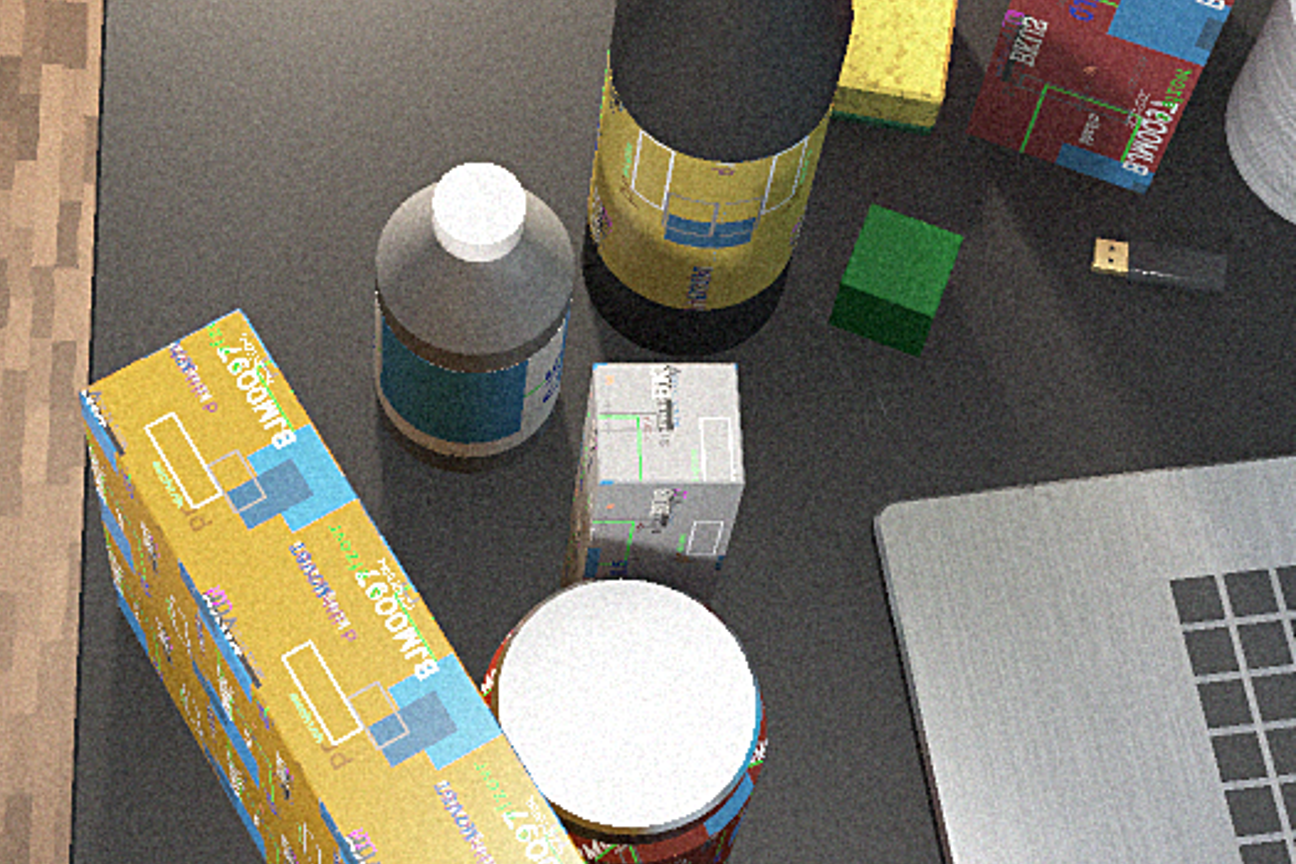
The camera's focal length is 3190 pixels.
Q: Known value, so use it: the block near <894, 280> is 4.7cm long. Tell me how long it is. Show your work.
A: Actual span = 4.7 cm, as given
There's nothing to calculate: the length is 4.7 cm.
